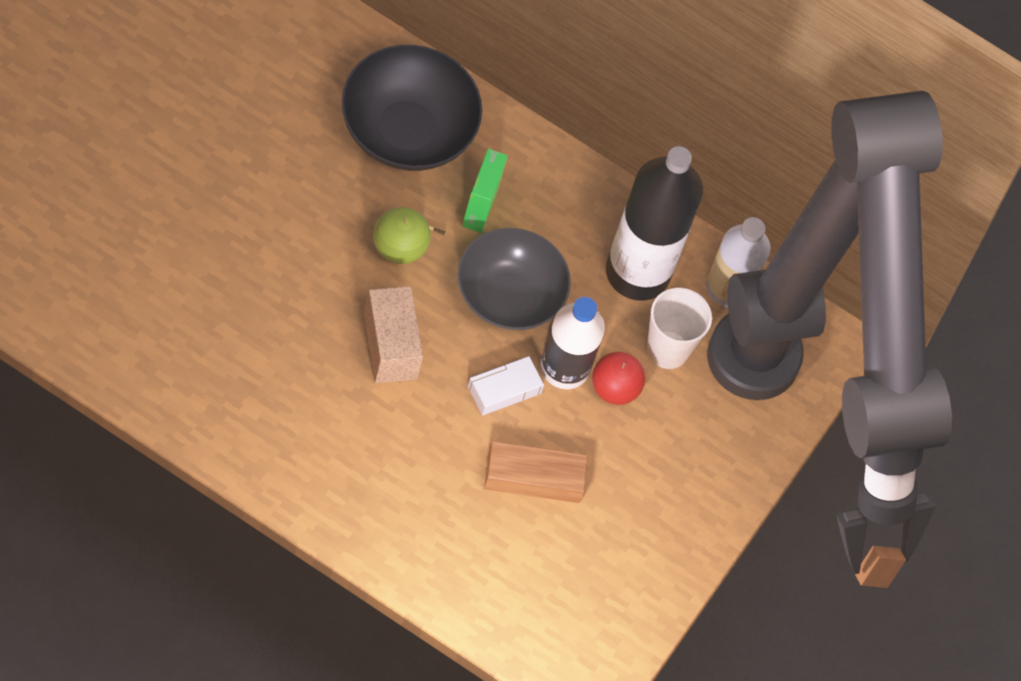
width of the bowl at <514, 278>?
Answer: ~0.15 m.
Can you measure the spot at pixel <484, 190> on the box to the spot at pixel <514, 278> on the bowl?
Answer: ~0.13 m.
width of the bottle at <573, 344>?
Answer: ~0.07 m.
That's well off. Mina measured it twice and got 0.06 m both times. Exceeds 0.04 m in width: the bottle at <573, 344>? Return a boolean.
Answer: True
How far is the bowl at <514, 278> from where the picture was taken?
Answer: ~4.83 m.
